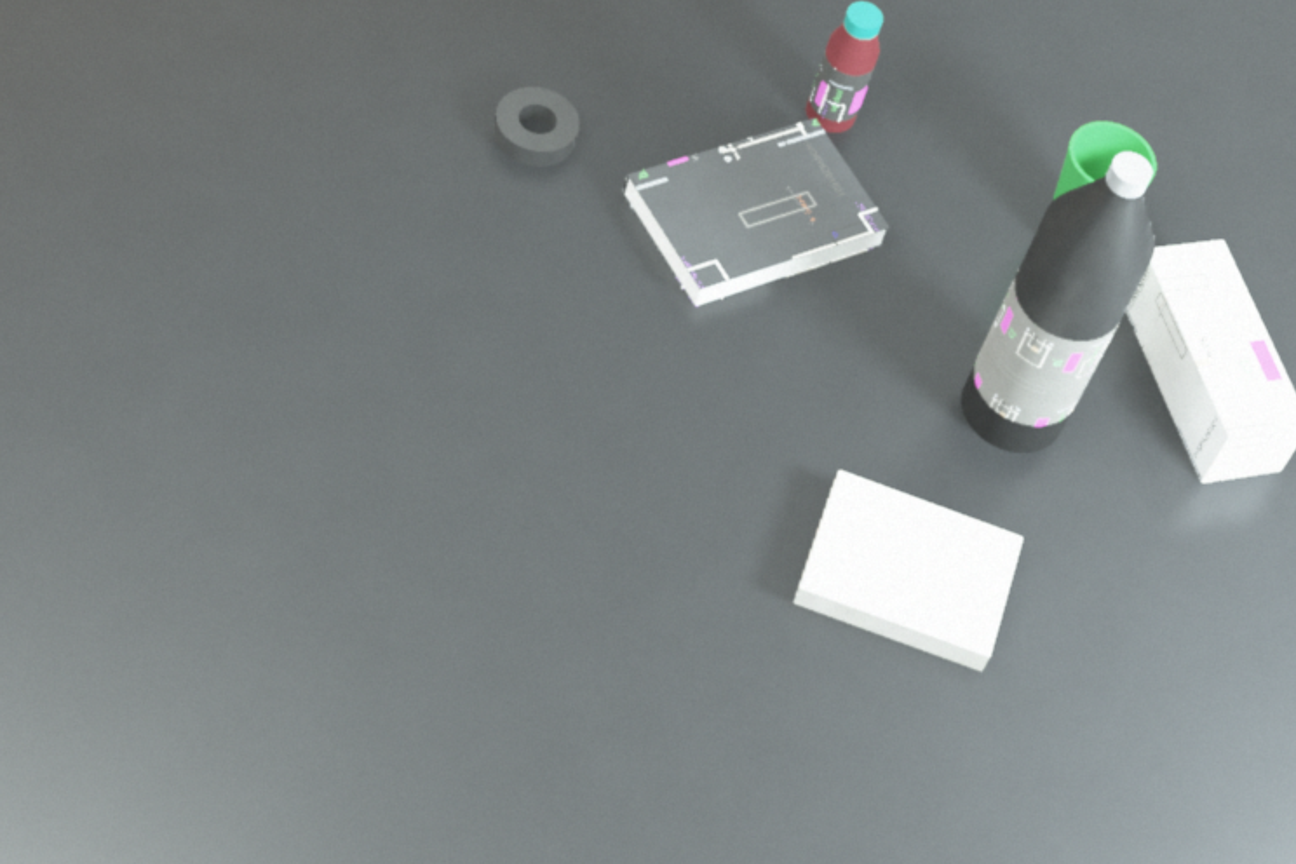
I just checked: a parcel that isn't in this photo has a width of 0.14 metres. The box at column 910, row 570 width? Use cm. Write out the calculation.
Depth ≈ 214.8 cm
Endpoints: (816, 536), (1003, 604)
Size in pixels = √((1003 − 816)² + (604 − 536)²) = 199 px
Focal length ≈ 2810 px
Real size = depth × size in pixels / focal length = 214.8 × 199 / 2810 = 15.2 cm
